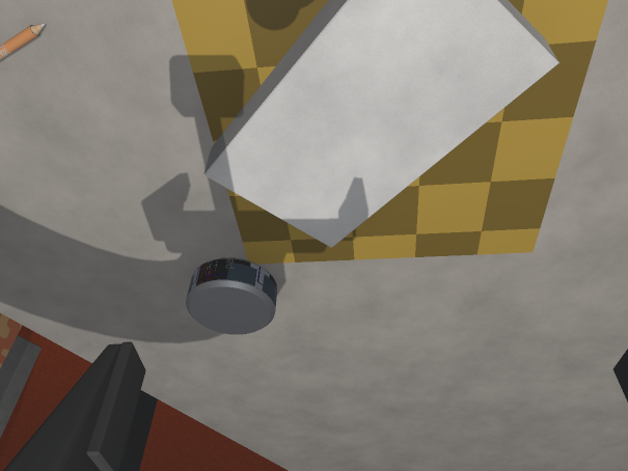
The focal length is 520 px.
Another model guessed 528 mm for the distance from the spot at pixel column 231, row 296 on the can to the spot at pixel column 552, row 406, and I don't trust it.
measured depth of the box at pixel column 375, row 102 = 325 mm
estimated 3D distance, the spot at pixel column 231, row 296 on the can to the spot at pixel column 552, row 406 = 475 mm
